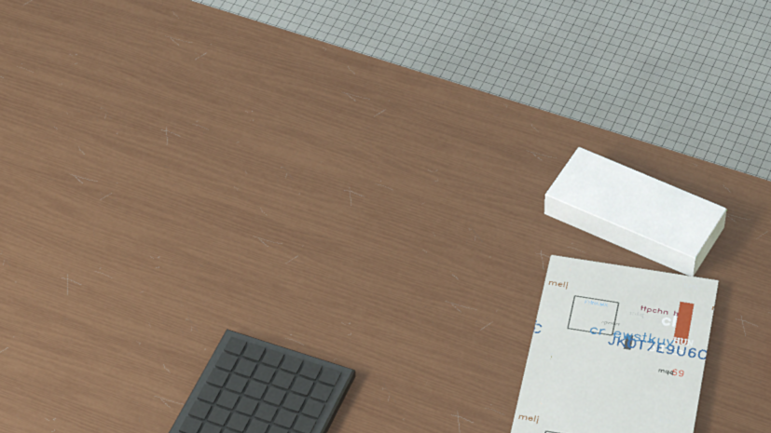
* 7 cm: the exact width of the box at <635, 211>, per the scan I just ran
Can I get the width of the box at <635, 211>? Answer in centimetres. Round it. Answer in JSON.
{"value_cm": 7}
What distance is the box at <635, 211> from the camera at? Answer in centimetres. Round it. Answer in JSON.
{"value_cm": 190}
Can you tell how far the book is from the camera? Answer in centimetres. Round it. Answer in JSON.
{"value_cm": 182}
